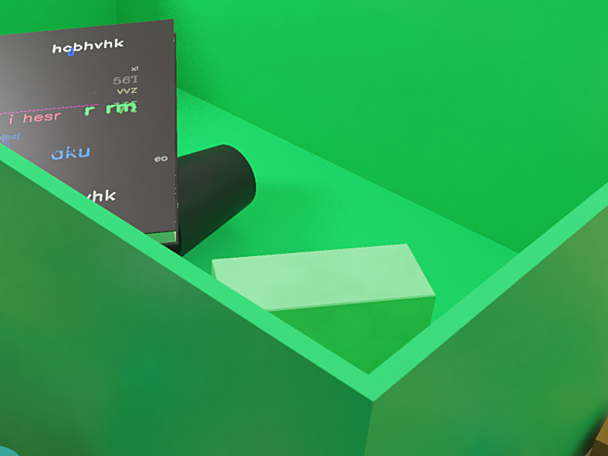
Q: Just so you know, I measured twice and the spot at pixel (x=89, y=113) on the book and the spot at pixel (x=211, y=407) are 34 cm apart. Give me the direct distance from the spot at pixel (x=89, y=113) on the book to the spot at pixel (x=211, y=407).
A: Straight line: 34 cm.
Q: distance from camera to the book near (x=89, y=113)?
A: It's 57.8 cm away.
